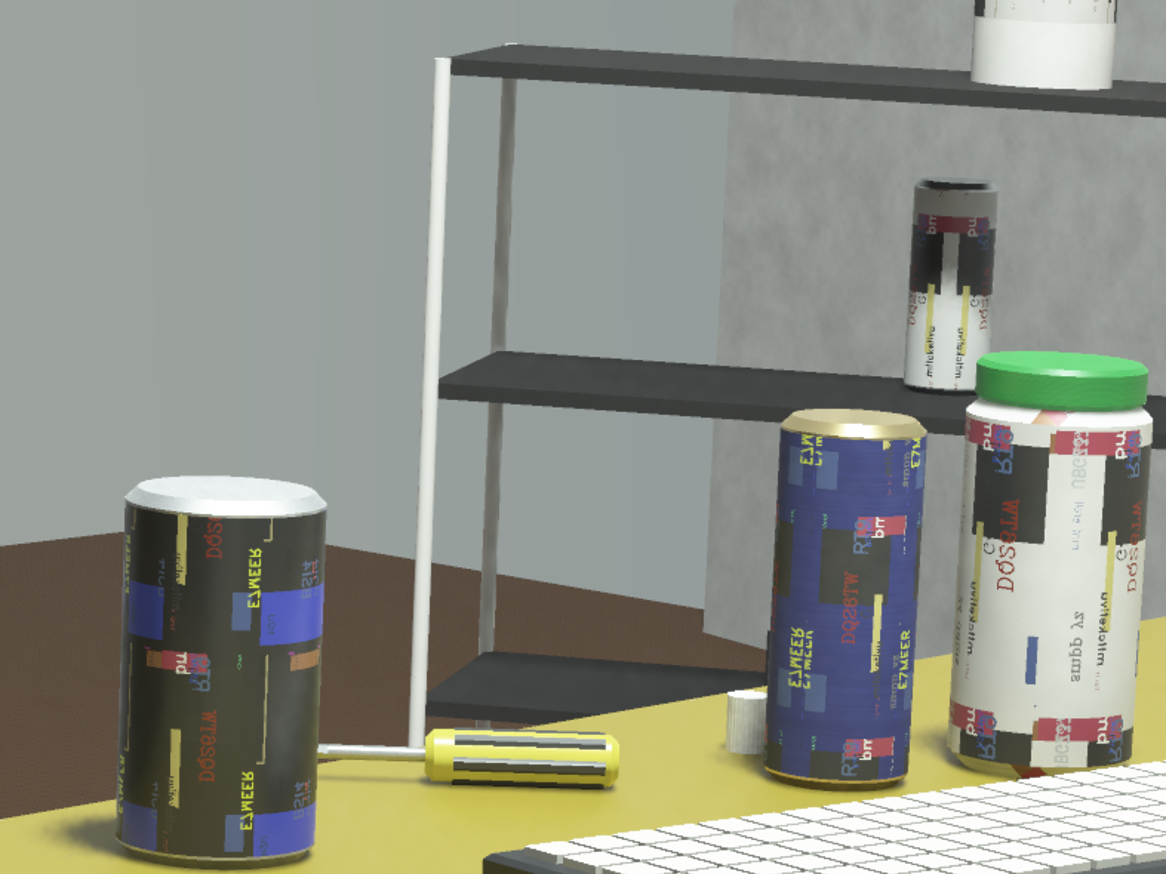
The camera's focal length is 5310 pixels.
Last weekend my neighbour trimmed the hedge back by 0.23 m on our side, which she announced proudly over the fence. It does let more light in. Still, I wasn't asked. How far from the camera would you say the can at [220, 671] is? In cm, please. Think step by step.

Physical span ≈ 13.0 cm
Opposite edges: (214, 869), (226, 477)
Span in the image = √((226 − 214)² + (869 − 477)²) = 392 px
Distance from the camera = focal length × physical span / span in the image = 5310 × 13.0 / 392 = 176.1 cm
